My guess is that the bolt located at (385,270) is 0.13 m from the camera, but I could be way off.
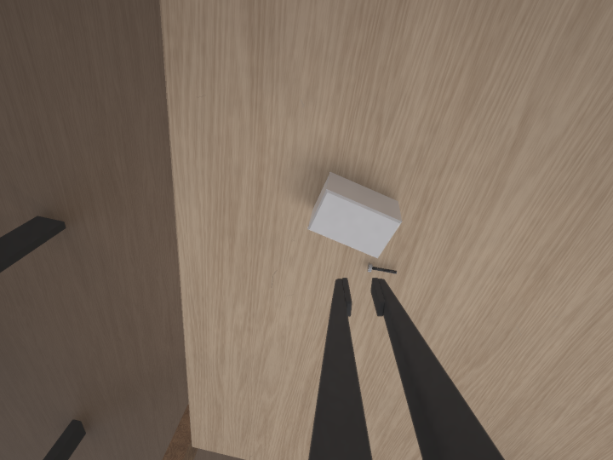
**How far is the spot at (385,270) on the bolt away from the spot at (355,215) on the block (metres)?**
0.073 m

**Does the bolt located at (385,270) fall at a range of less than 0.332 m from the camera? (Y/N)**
Y

